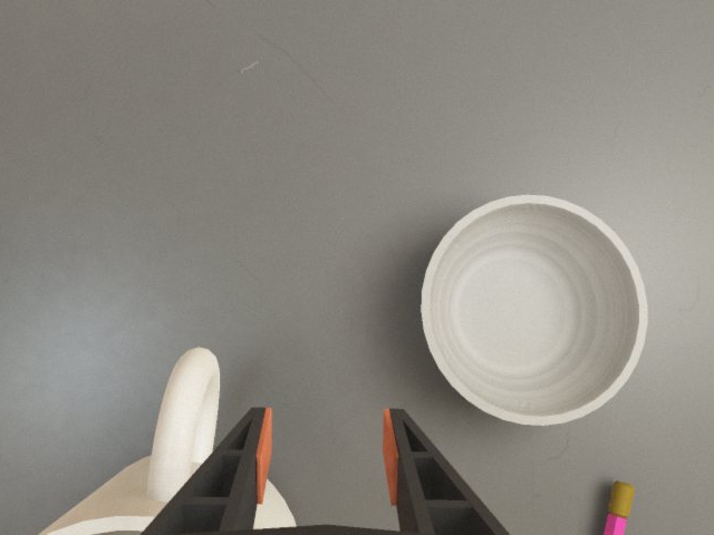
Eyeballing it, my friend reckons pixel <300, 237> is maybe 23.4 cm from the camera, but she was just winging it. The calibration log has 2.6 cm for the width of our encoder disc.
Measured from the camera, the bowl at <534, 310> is 26.9 cm away.
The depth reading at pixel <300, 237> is 26.7 cm.
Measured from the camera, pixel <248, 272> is 26.3 cm away.
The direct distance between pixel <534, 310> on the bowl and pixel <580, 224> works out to 3.8 cm.
